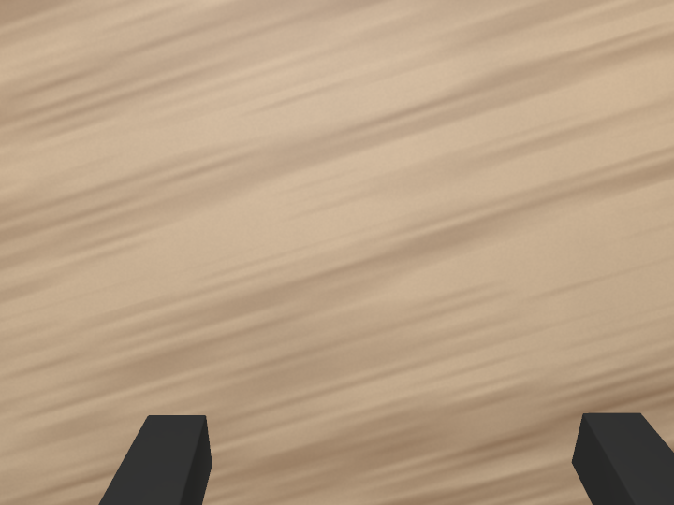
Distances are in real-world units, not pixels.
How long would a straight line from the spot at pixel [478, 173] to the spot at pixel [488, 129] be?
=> approx. 1.2 centimetres
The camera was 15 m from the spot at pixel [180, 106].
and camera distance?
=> About 15.1 centimetres, going by the photo. Is 15 m a typo?
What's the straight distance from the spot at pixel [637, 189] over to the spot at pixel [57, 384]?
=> approx. 16.6 centimetres
